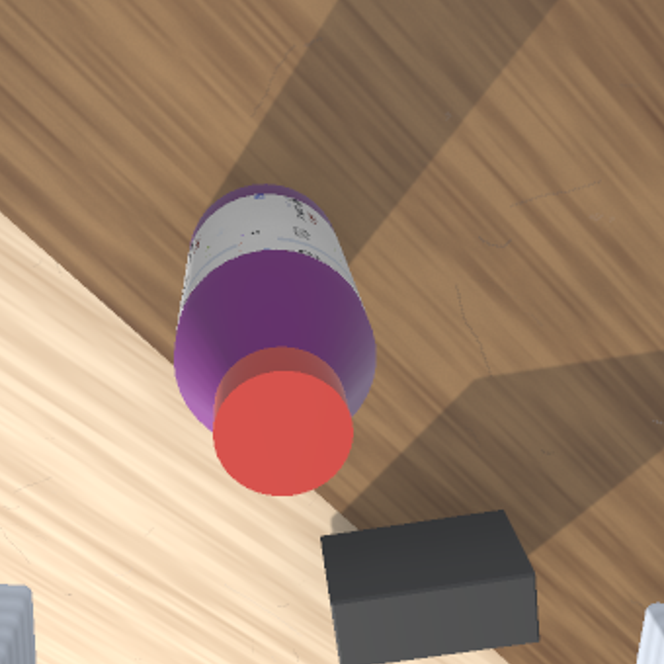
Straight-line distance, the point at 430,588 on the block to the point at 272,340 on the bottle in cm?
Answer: 15.2 cm
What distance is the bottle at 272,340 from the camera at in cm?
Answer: 21 cm
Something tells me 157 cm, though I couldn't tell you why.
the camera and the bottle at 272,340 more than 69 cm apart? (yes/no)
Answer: No
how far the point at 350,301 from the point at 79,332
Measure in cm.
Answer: 13.4 cm
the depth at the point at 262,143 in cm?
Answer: 30.4 cm
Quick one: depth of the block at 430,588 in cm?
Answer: 32.6 cm
